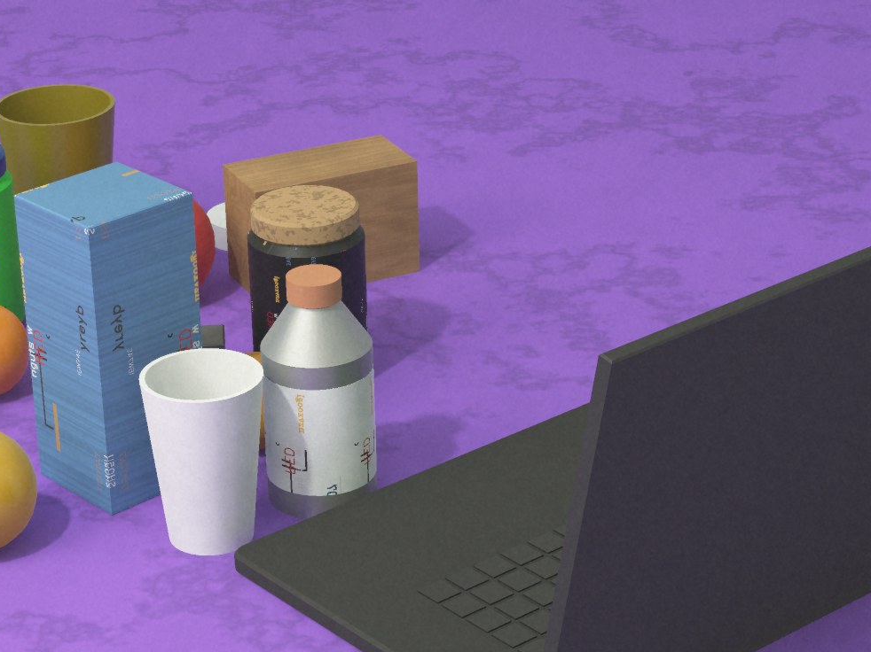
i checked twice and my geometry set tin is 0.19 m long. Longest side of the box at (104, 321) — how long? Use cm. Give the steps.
Distance ≈ 140.6 cm
Endpoints: (100, 166), (133, 505)
Size in the image = √((133 - 100)² + (505 - 166)²) = 341 px
Focal length ≈ 2520 px
Actual size = distance · size in the image / focal length = 140.6 · 341 / 2520 = 19.0 cm
